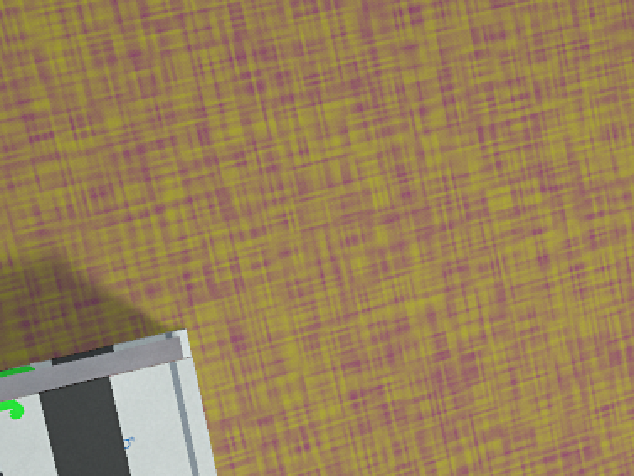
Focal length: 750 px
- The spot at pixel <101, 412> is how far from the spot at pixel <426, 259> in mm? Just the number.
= 92
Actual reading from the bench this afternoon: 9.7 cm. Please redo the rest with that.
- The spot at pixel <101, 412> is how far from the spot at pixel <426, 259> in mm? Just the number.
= 97
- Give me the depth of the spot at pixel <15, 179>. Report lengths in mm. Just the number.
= 187
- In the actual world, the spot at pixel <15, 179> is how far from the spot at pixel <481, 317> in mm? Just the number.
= 134
